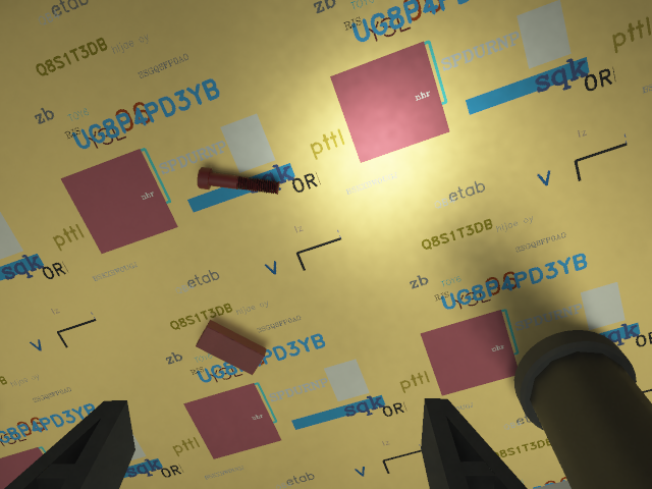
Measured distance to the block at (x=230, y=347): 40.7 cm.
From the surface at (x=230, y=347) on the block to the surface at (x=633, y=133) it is 30.1 cm.
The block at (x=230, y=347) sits 40.7 cm from the camera.
